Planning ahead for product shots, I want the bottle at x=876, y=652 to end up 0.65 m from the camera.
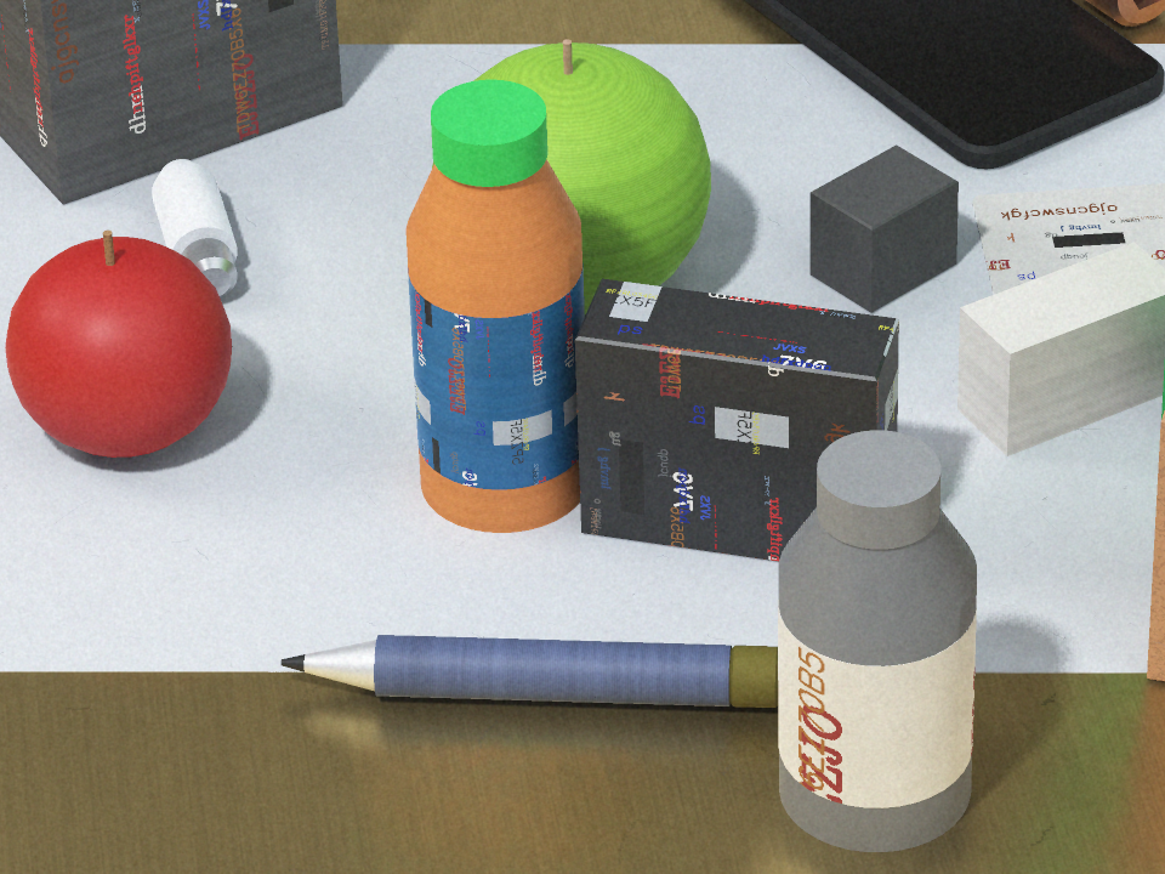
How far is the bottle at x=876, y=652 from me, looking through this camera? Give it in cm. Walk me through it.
Physical size: about 4.8 cm
Edge pixels: (778, 640), (975, 640)
Apparent size = 975 - 778 = 197 px
Focal length: about 5120 px
Distance = focal length * physical size / apparent size = 5120 * 4.8 / 197 = 124.8 cm
